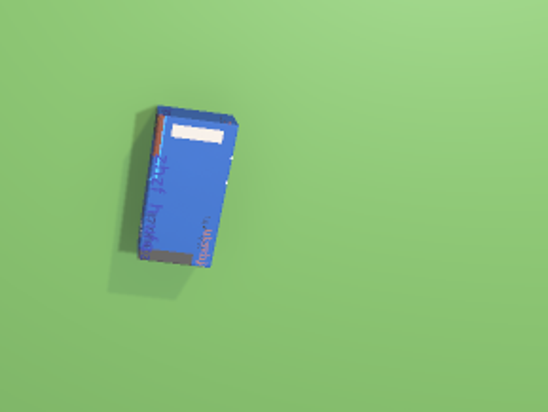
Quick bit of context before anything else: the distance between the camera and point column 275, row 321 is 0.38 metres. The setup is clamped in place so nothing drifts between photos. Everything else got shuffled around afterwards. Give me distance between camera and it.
0.38 metres
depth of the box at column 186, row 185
0.318 metres
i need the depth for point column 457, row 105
0.354 metres
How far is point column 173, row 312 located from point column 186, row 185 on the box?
0.085 metres
